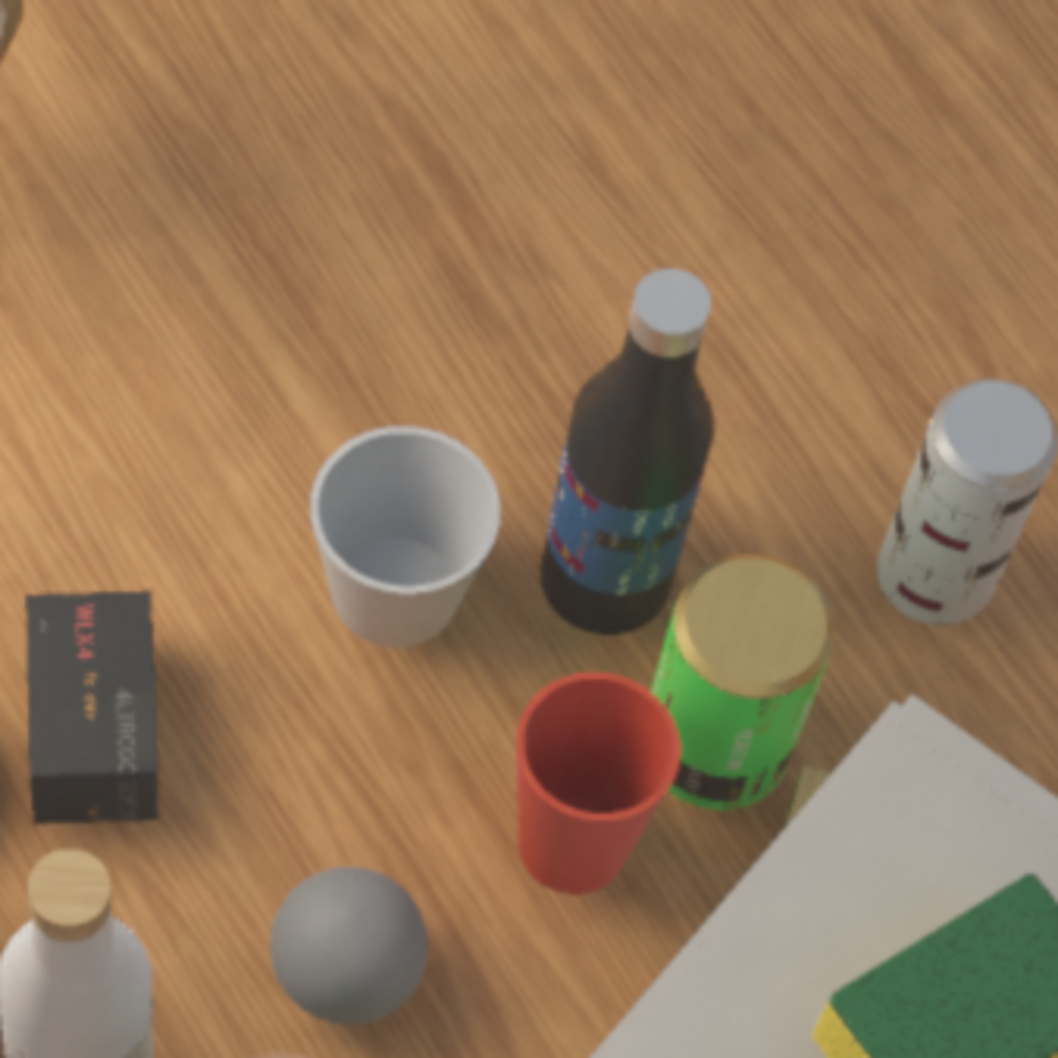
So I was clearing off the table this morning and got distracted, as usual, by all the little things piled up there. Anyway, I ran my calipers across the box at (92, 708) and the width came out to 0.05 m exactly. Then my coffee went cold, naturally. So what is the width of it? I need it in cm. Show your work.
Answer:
True size = 5.0 cm (from the question)
There's nothing to calculate: the width is 5.0 cm.
